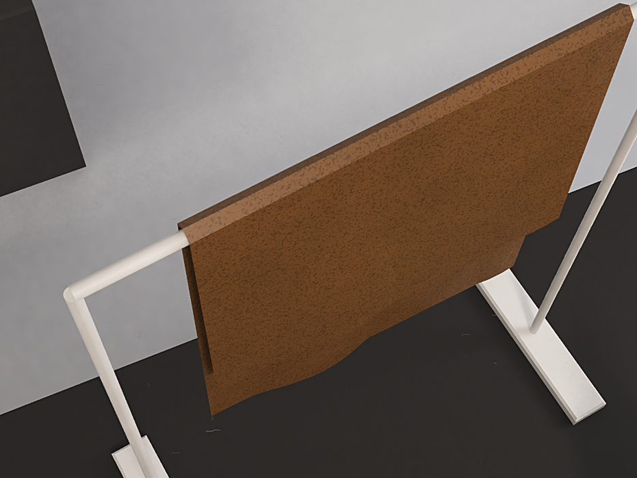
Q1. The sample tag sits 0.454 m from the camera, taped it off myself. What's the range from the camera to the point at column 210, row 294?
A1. Approximately 0.527 m.

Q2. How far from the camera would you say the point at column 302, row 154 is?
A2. Approximately 1.736 m.

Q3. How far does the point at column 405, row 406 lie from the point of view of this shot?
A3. Approximately 0.934 m.

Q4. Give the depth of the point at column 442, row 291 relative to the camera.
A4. Approximately 0.76 m.

